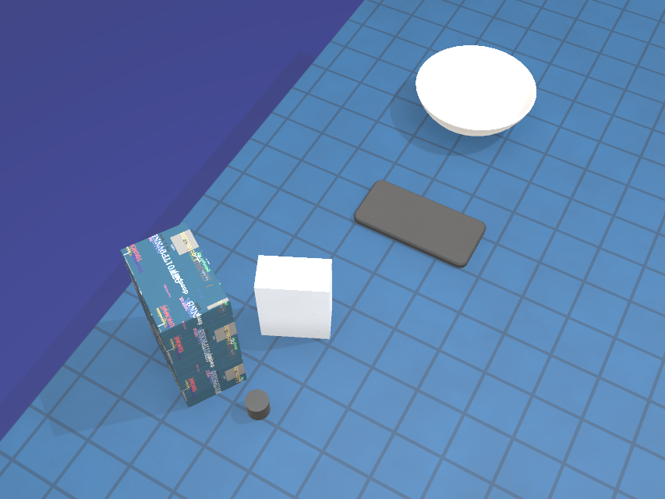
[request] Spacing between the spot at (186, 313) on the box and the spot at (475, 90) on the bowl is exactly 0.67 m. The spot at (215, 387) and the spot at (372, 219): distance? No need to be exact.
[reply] 0.33 m
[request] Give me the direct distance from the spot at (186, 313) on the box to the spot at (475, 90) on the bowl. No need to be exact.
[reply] 0.67 m
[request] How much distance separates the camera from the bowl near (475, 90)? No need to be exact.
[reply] 1.27 m
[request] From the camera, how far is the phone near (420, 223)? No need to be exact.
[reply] 1.12 m
